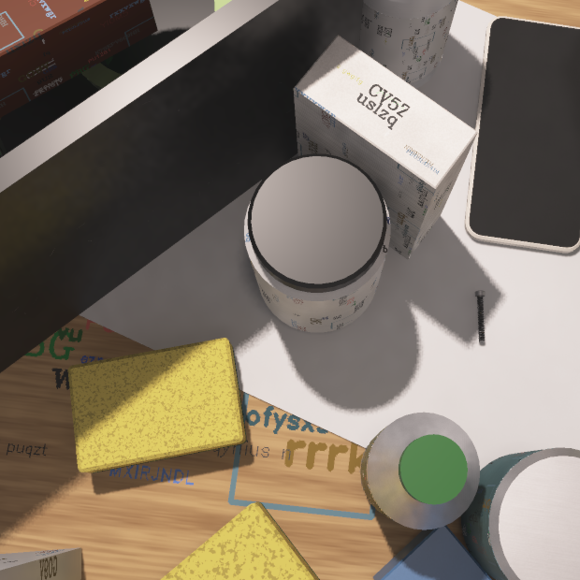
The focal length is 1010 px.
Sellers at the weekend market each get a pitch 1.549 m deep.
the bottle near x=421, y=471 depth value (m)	0.448
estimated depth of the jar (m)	0.489
